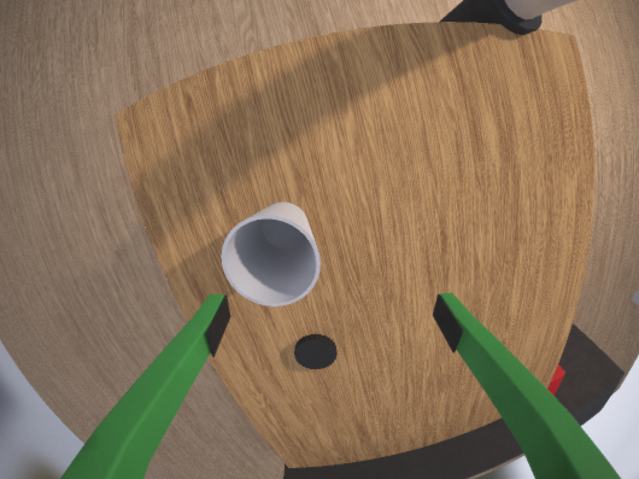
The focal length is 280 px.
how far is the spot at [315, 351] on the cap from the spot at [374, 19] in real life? 1.187 m.
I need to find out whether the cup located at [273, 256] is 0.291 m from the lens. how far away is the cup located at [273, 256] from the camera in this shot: 0.286 m.
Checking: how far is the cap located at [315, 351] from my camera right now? 0.349 m.
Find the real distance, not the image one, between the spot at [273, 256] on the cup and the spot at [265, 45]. 1.017 m.
